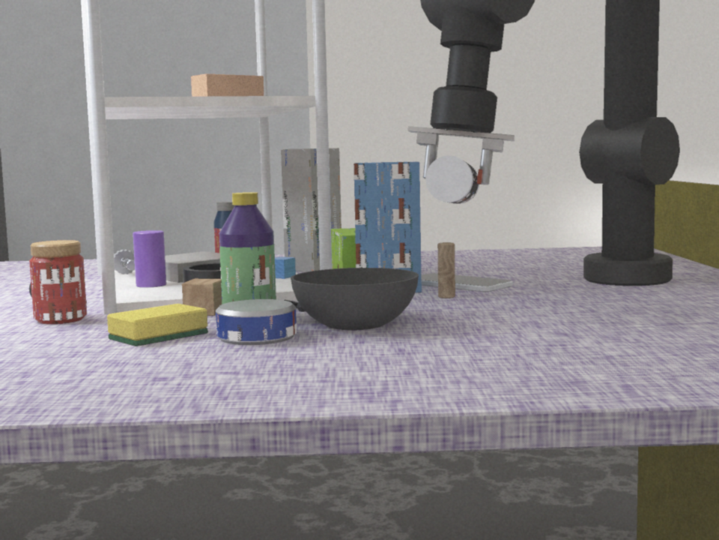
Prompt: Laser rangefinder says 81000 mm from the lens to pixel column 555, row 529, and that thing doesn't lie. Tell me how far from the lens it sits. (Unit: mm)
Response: I think there's been a mix-up: it looks like 1919 mm, not 81000 mm.

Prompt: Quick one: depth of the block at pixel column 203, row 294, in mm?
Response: Approximately 1109 mm.

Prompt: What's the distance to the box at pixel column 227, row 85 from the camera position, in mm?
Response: Approximately 1402 mm.

